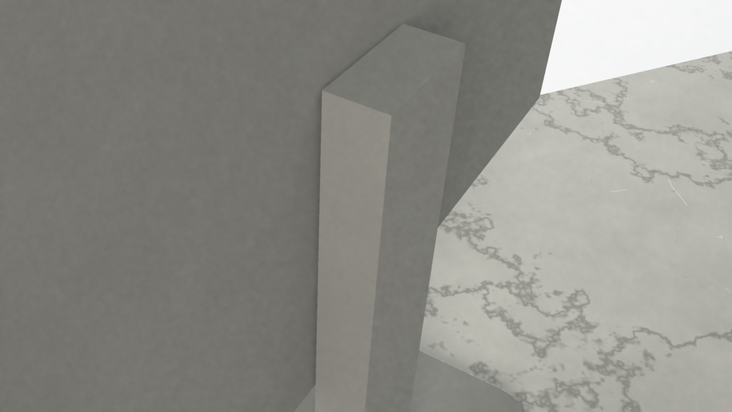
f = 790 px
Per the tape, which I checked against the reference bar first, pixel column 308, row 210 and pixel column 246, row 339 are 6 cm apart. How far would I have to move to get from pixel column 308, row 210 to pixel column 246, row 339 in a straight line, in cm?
6 cm
